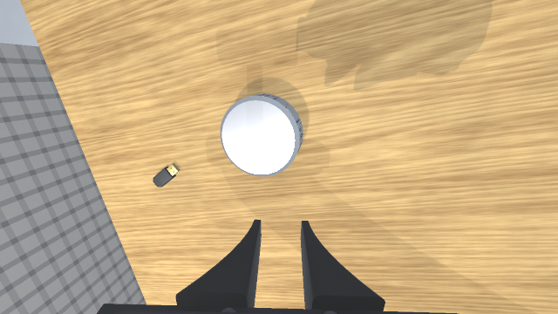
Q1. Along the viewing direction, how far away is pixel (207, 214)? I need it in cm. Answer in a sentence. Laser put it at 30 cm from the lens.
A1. The depth of pixel (207, 214) is 30 cm.

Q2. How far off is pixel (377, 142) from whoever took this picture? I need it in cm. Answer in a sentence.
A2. Pixel (377, 142) is at a depth of 23 cm.

